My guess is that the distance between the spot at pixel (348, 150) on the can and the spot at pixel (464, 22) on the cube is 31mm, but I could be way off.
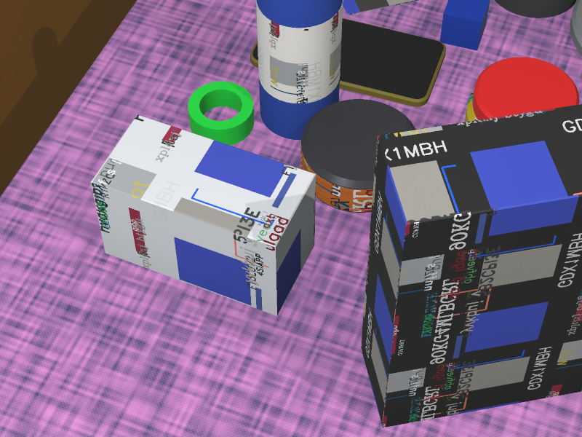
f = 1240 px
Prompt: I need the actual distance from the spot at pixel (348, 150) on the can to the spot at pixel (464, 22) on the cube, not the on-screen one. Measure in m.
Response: 0.168 m

